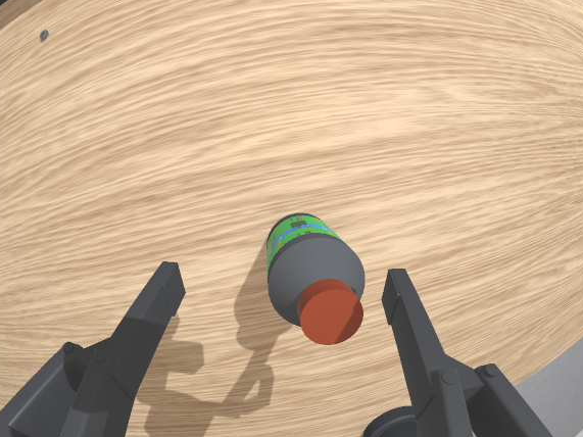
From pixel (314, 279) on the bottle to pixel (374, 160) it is 14.6 centimetres.
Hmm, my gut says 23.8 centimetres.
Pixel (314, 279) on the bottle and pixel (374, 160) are 14.6 centimetres apart.
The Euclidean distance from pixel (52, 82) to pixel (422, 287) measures 43.5 centimetres.
